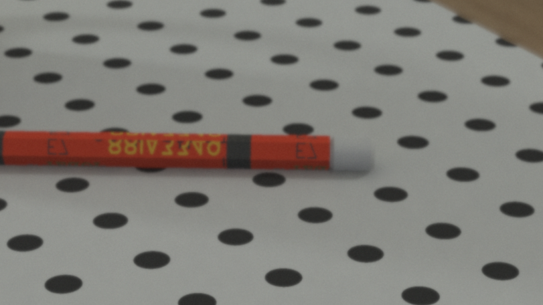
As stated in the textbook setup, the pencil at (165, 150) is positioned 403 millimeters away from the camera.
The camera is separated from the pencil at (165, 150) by 403 millimeters.
